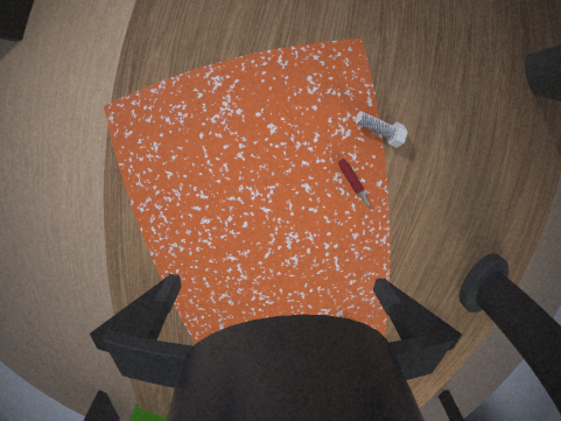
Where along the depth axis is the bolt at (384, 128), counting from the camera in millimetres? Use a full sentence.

The z-distance from the camera to the bolt at (384, 128) is 193 mm.

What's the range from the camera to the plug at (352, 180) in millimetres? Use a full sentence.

Relative to the camera, the plug at (352, 180) sits at a depth of 212 mm.

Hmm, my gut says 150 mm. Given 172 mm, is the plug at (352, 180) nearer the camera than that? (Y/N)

N

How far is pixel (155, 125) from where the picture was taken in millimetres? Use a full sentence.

Relative to the camera, pixel (155, 125) sits at a depth of 195 mm.

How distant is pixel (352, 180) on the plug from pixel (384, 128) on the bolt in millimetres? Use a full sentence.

In the real scene, pixel (384, 128) on the bolt and pixel (352, 180) on the plug are separated by 52 mm, point to point.

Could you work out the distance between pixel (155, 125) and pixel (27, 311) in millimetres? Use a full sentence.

The segment joining pixel (155, 125) and pixel (27, 311) has a length of 2809 mm.

